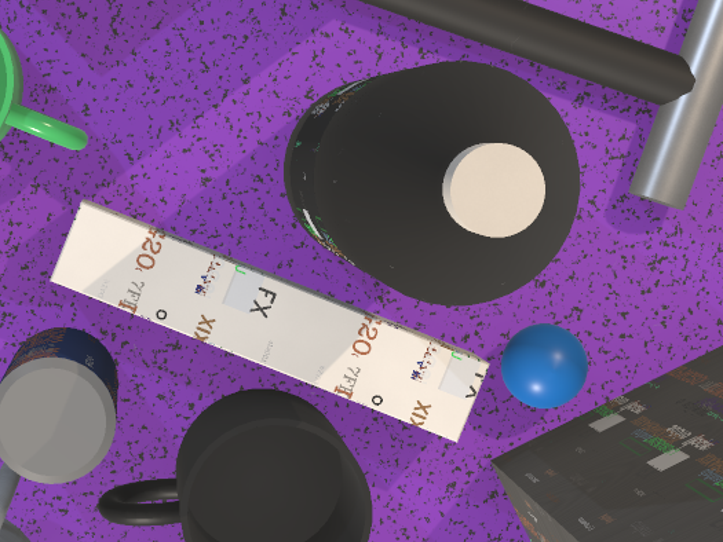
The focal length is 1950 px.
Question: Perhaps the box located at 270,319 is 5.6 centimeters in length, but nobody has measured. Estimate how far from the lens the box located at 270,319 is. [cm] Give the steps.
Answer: True size ≈ 20.0 cm
Edge pixels: (66, 239), (474, 401)
Size in the image = √((474 - 66)² + (401 - 239)²) = 439 px
Distance from the camera = focal length · true size / size in the image = 1950 · 20.0 / 439 = 88.8 cm
